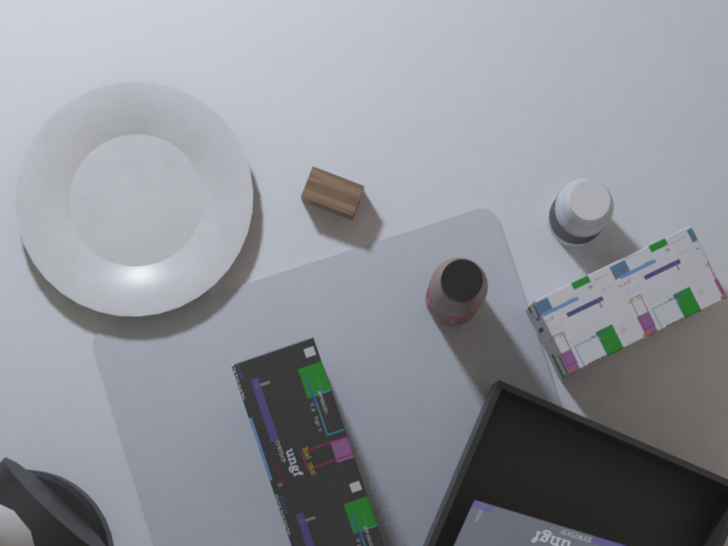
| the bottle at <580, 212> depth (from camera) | 1.35 metres. |
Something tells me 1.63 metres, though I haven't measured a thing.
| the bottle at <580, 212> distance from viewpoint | 1.35 metres. |
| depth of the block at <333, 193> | 1.42 metres. |
